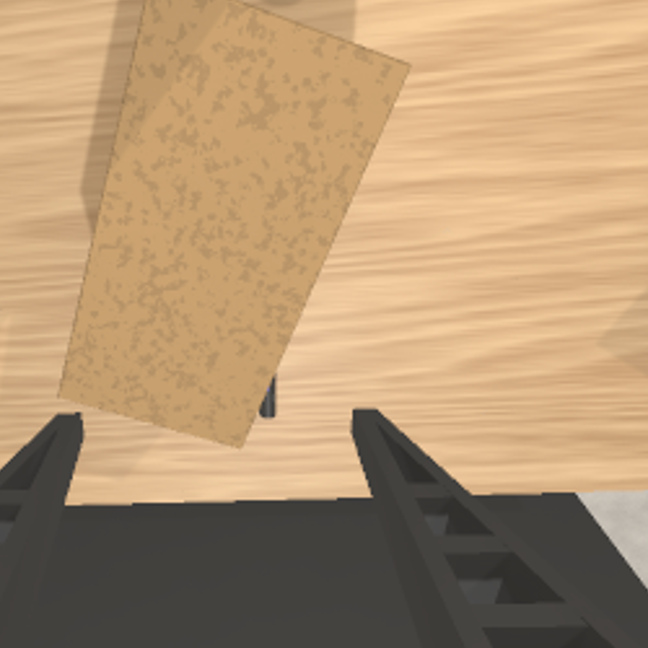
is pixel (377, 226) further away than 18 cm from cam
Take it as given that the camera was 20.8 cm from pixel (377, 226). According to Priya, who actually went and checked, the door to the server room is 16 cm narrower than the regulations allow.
Yes.
